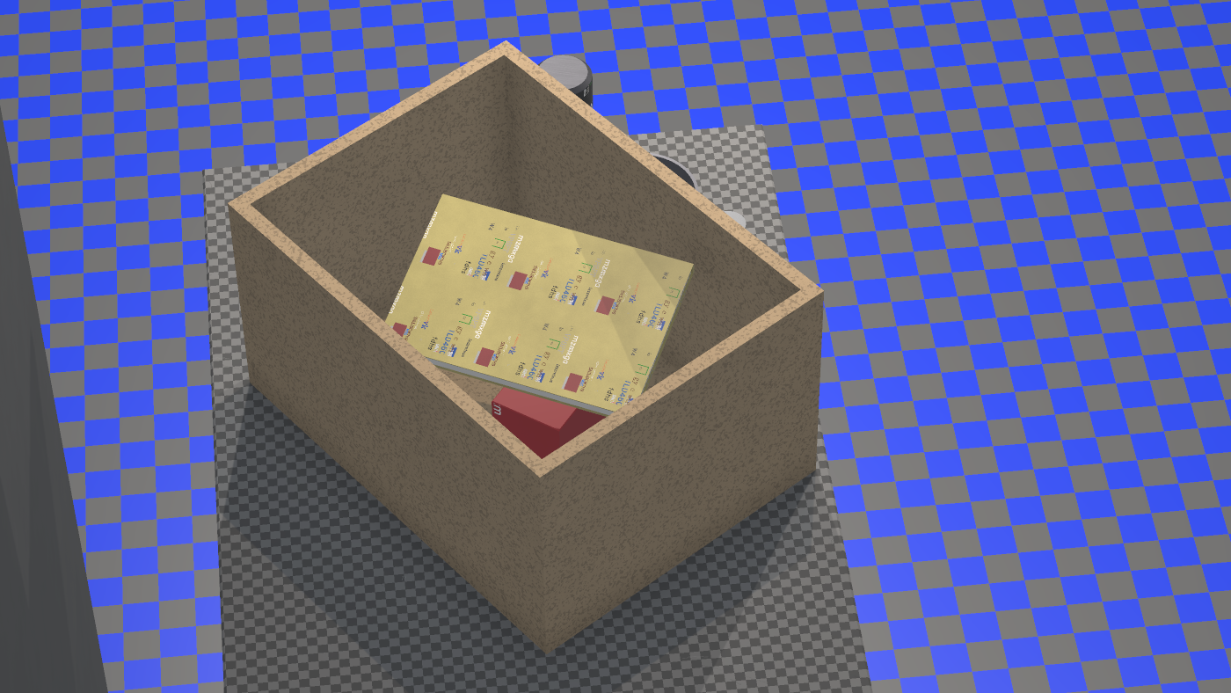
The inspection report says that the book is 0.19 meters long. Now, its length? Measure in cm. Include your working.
Physical size = 19.0 cm, as given
So the length is 19.0 cm.
